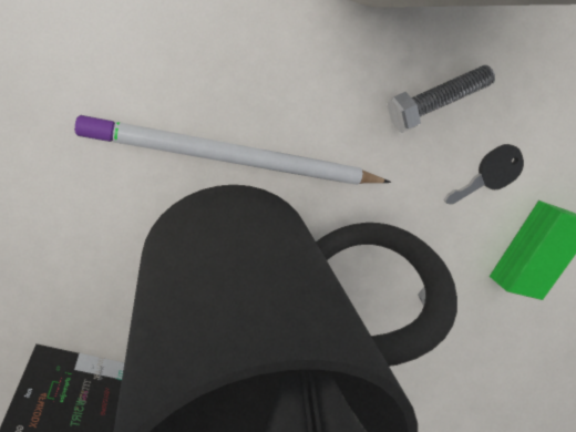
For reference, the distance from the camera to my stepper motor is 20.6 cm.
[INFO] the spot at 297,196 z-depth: 19.8 cm.
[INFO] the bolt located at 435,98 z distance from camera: 17.9 cm.
